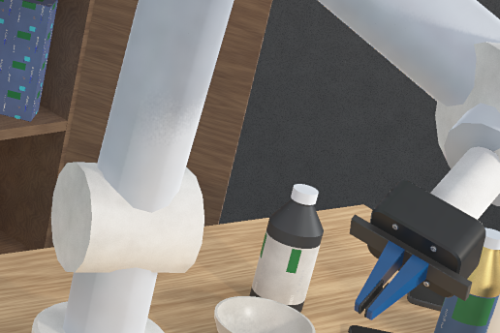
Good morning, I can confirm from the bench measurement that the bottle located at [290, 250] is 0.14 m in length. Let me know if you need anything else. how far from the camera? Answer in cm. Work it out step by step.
Real size = 14.0 cm (as stated)
Opposite edges: (275, 300), (307, 185)
Size in the image = √((307 − 275)² + (300 − 185)²) = 119 px
Focal length ≈ 1400 px
Depth = focal length × real size ÷ size in the image = 1400 × 14.0 ÷ 119 = 164.7 cm
